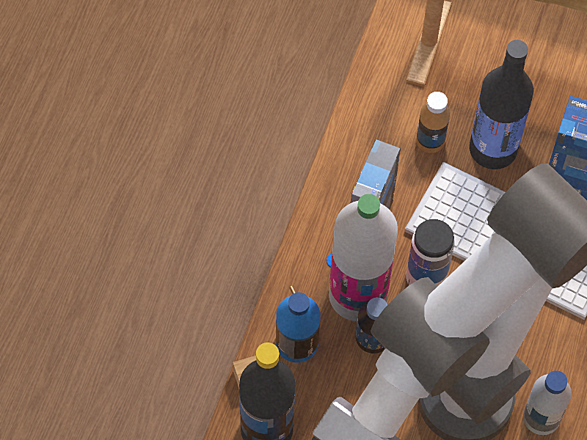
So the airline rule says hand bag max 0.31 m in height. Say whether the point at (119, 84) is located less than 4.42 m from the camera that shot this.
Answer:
Yes
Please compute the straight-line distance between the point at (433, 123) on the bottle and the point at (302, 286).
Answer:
0.31 m
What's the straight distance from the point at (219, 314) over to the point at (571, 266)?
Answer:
1.43 m
